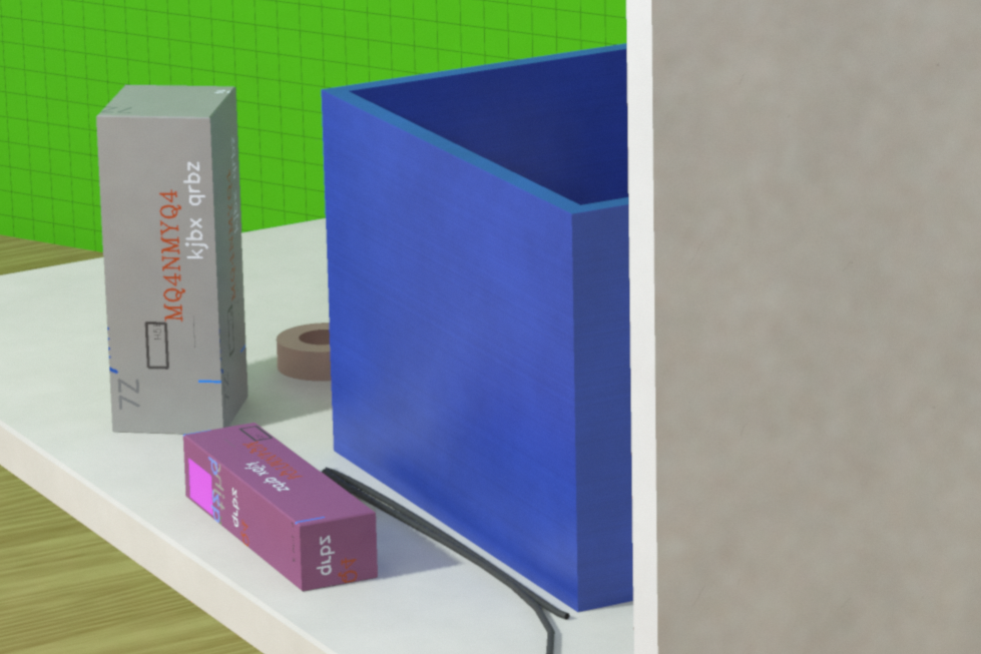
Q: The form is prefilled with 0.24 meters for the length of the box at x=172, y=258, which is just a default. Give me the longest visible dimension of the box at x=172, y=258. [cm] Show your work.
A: Distance ~ 255.6 cm
Edges: (165, 86), (179, 434)
Apparent size = sqrt((179 - 165)**2 + (434 - 86)**2) = 348 px
Focal length ~ 4280 px
Physical size = distance * apparent size / focal length = 255.6 * 348 / 4280 = 20.8 cm
